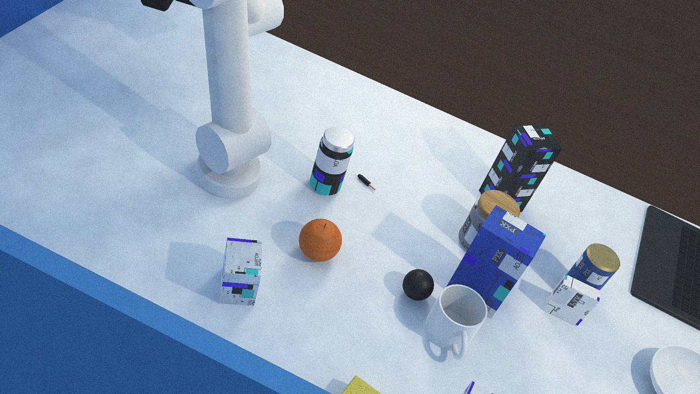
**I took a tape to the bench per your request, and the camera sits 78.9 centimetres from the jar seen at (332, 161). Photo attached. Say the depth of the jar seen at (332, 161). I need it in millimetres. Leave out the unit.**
789

